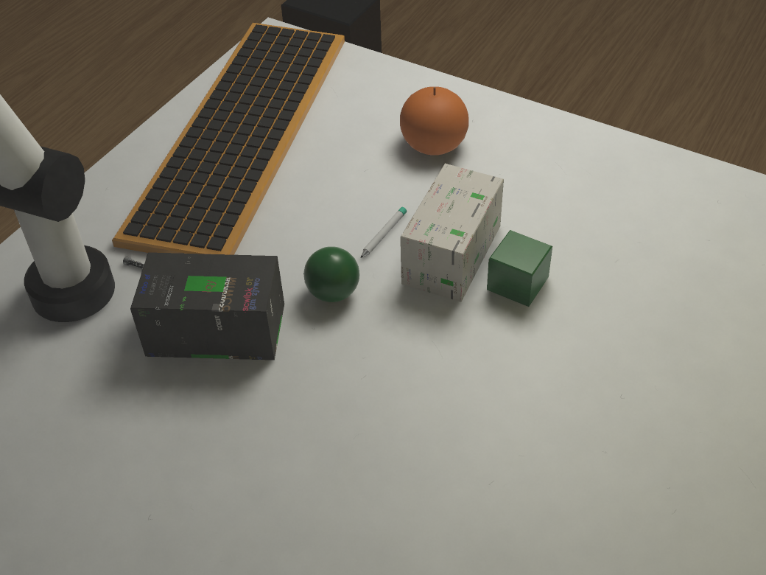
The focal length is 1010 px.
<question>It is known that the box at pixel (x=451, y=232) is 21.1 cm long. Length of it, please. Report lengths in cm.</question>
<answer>21.1 centimeters.</answer>
